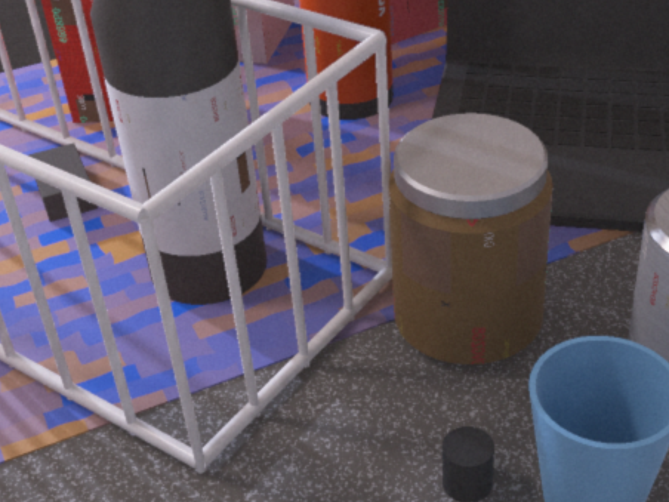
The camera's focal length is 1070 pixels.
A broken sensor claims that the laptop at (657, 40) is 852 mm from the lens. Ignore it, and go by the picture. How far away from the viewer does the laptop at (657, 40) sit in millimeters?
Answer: about 828 mm
